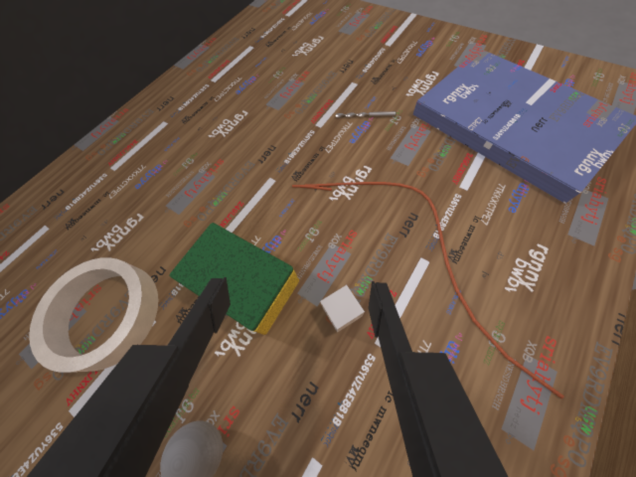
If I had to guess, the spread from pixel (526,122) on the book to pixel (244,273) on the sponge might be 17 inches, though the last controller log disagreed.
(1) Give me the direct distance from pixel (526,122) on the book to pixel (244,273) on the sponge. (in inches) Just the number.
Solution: 13.2
